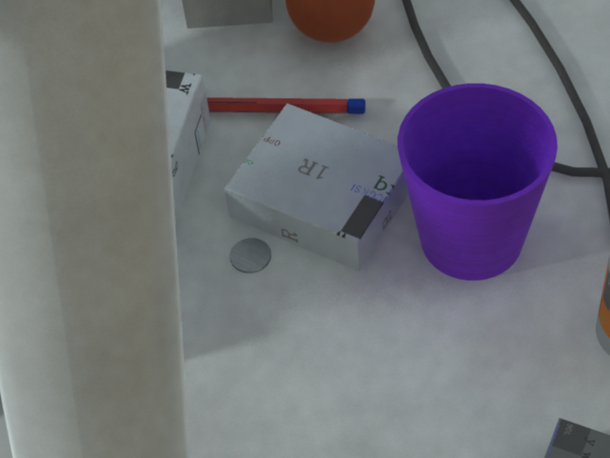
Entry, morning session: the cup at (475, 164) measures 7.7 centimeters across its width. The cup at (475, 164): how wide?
7.7 centimeters
